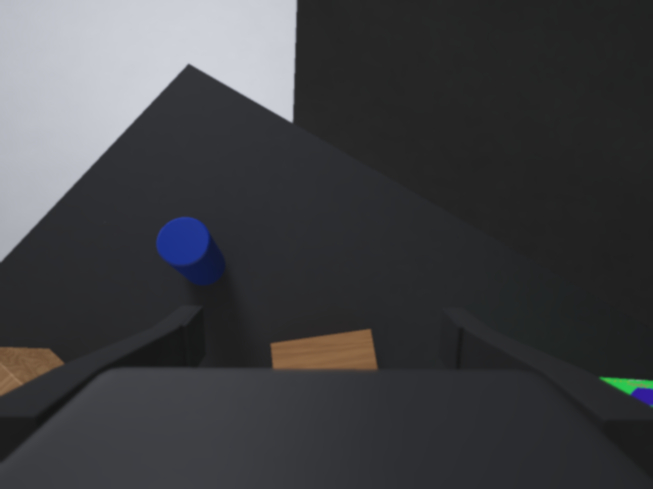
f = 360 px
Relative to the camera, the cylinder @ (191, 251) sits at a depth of 0.222 m.
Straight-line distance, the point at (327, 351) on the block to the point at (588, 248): 0.547 m.
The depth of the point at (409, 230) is 0.312 m.
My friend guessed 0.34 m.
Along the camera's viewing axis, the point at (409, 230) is 0.312 m out.
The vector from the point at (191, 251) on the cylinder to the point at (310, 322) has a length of 0.107 m.
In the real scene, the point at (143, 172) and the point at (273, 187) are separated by 0.108 m, point to point.
